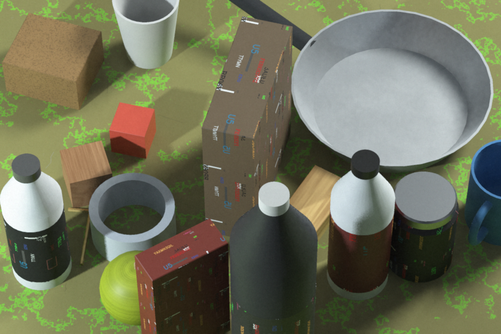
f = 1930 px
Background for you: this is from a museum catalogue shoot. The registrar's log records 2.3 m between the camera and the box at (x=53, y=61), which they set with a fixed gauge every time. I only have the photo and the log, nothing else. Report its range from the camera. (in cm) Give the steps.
Distance from the camera ≈ 230.0 cm (as stated)
No estimate is needed, so the answer is 230.0 cm.
